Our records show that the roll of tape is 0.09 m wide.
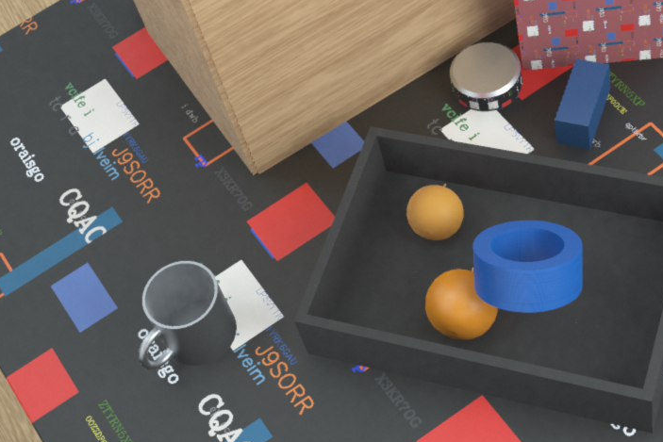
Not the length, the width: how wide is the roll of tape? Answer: 0.09 m
